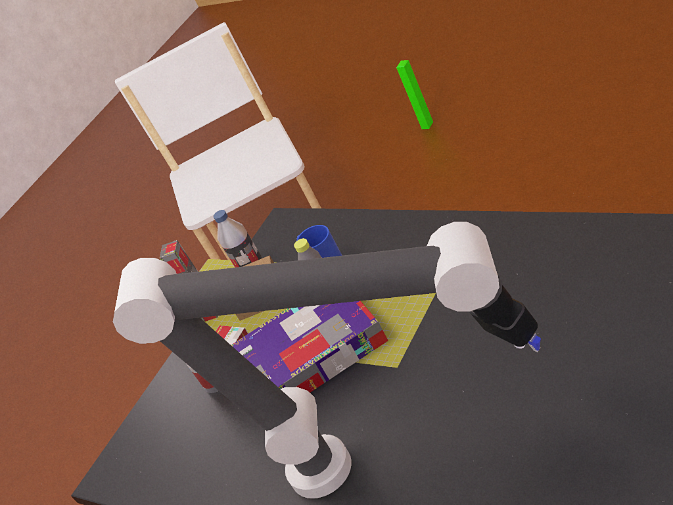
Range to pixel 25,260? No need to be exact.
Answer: 4.3m
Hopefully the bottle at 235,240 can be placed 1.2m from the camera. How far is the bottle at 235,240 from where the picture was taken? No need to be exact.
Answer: 2.2m
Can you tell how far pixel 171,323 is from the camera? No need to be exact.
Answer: 1.4m
